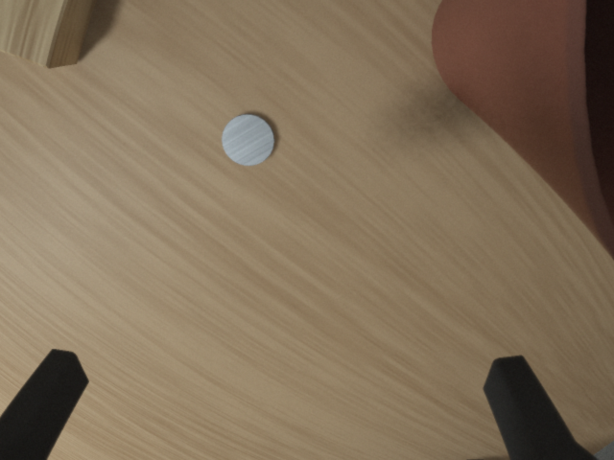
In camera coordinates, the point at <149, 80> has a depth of 5.6 inches.
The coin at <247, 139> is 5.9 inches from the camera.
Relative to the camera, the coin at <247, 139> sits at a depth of 5.9 inches.
